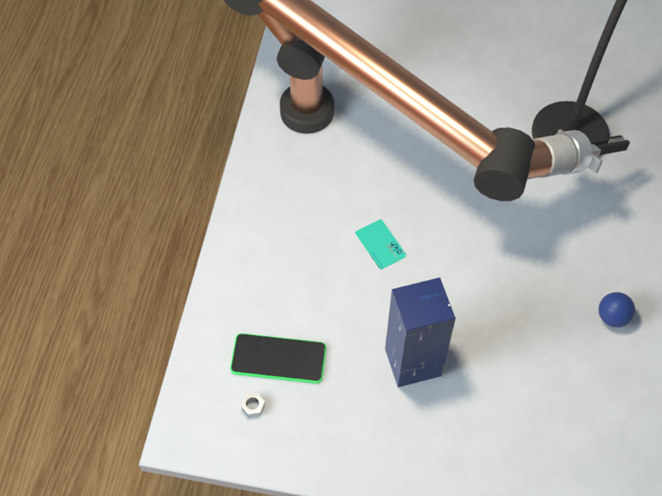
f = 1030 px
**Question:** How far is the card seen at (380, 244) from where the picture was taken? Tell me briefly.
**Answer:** That's 1.74 meters.

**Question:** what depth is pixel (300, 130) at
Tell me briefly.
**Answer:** Depth: 1.85 meters.

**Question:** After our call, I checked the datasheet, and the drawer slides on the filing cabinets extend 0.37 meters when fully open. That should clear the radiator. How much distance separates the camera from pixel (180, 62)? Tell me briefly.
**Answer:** 3.07 meters.

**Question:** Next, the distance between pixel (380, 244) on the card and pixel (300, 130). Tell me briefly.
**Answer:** 0.27 meters

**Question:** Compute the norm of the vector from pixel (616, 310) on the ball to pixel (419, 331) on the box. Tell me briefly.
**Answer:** About 0.37 meters, straight-line.

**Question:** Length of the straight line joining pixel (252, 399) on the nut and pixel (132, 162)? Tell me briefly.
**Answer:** About 1.44 meters apart.

